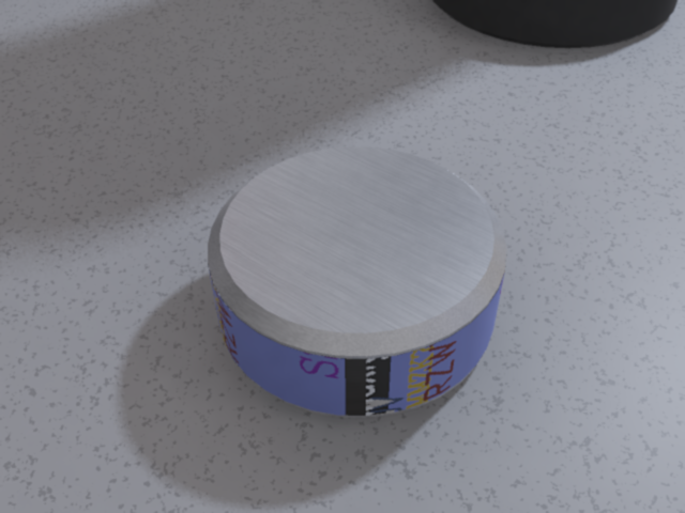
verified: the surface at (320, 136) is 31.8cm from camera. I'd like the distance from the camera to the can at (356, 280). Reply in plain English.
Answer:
Relative to the camera, the can at (356, 280) sits at a depth of 20.9cm.
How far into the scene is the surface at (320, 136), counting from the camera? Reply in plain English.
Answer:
The camera is separated from the surface at (320, 136) by 31.8cm.
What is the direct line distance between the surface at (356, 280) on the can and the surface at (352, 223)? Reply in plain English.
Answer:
The distance from the surface at (356, 280) on the can to the surface at (352, 223) is 2.3cm.
